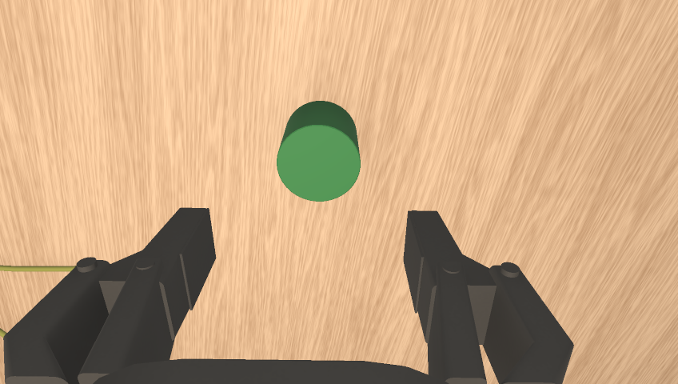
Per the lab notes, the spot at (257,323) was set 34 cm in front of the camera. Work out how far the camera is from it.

34 cm

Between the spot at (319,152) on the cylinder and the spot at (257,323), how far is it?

Approximately 18.2 cm

